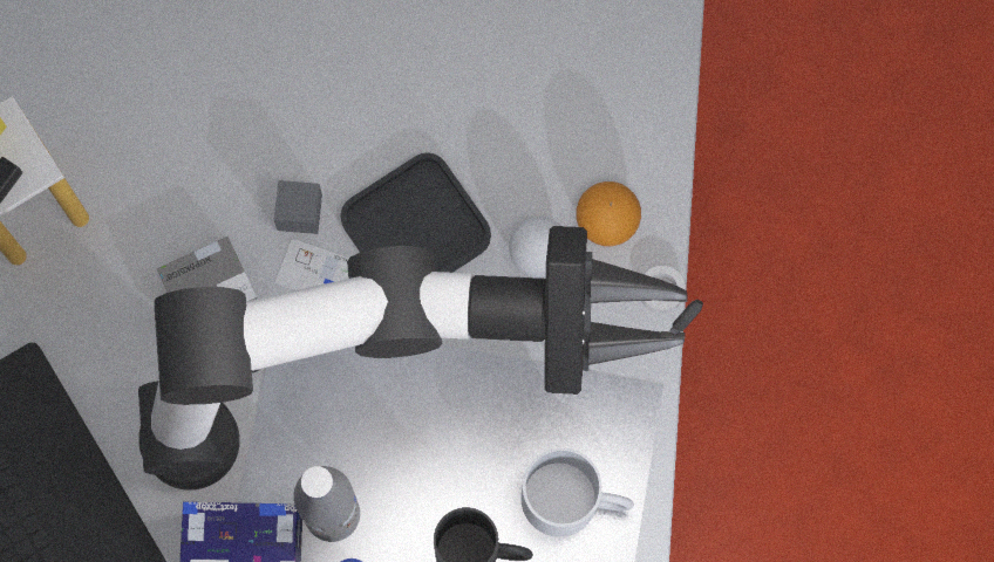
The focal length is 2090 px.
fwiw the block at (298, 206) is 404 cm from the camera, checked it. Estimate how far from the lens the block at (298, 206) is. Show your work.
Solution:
Depth ≈ 404.0 cm (given)
So the depth is 404.0 cm.
